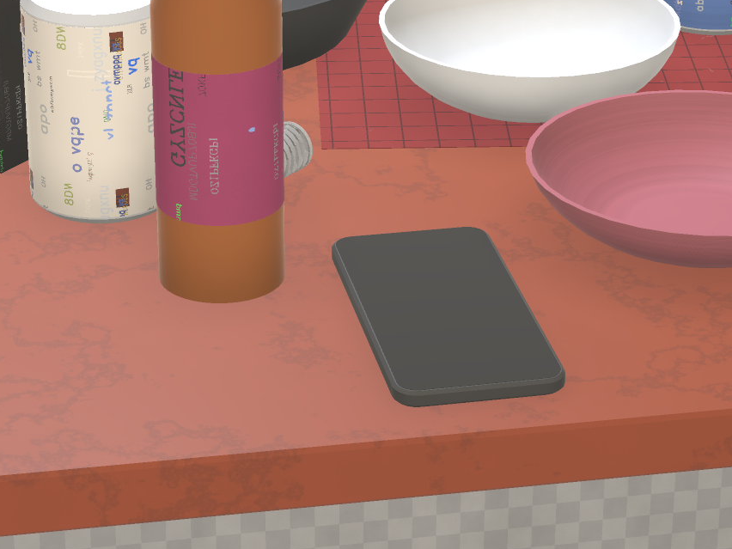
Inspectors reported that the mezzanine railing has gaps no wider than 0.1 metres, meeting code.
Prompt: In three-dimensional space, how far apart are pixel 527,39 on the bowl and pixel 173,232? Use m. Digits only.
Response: 0.3

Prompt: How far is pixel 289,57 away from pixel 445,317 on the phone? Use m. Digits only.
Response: 0.3

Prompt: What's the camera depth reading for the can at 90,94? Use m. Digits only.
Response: 1.3

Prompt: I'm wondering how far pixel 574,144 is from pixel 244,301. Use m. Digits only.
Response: 0.2

